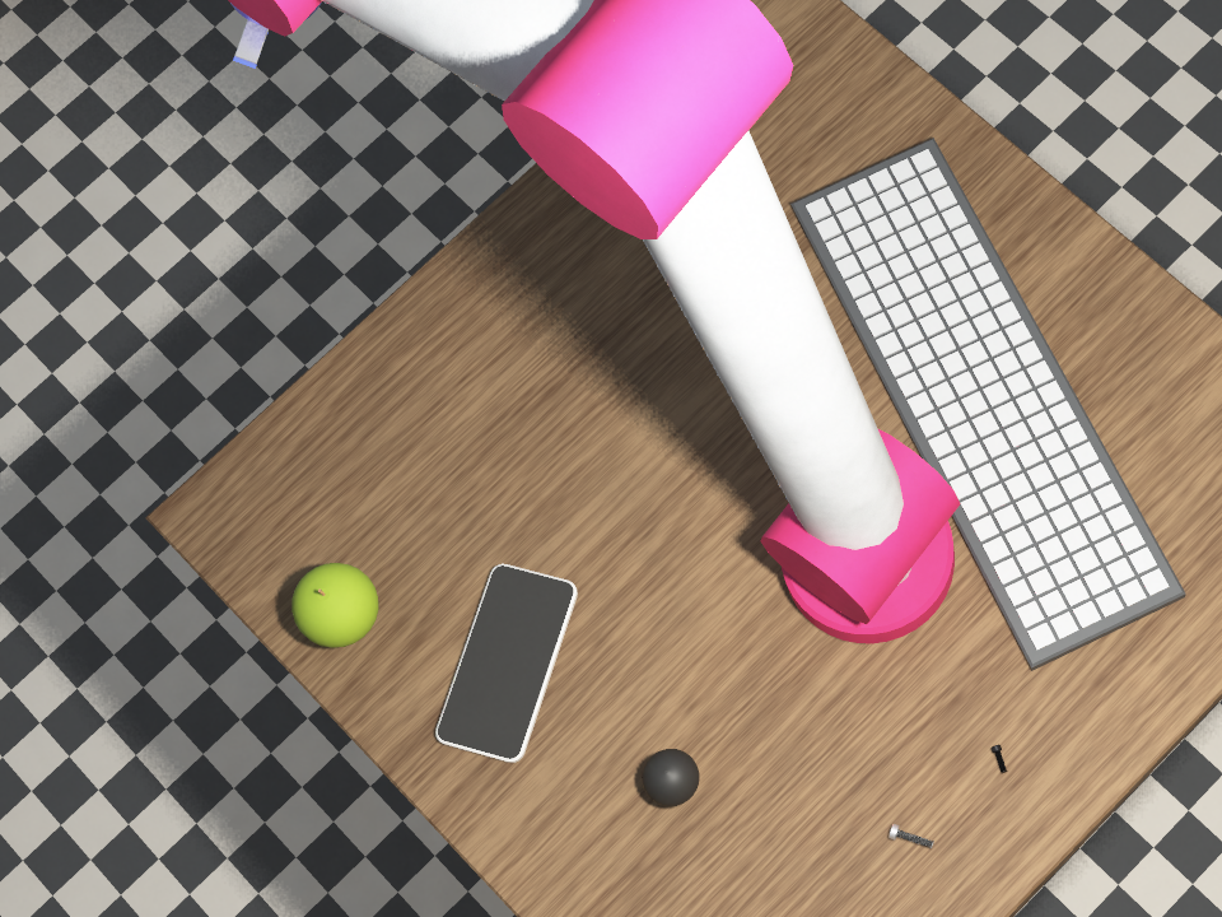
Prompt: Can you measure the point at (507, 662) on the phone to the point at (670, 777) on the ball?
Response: 17 cm.

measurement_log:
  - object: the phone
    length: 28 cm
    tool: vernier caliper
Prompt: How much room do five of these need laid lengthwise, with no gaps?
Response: 140 cm.

